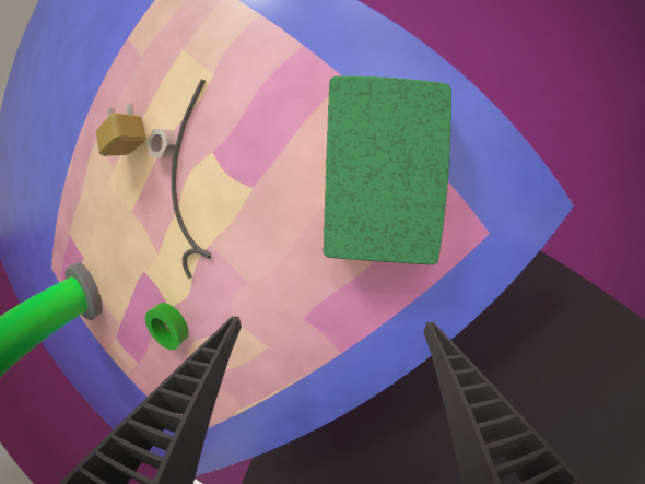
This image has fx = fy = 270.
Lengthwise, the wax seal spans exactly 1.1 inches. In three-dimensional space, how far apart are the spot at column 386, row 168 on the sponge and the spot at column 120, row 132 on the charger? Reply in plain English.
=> About 8.8 inches, straight-line.
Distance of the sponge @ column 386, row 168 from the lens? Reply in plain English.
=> 5.7 inches.
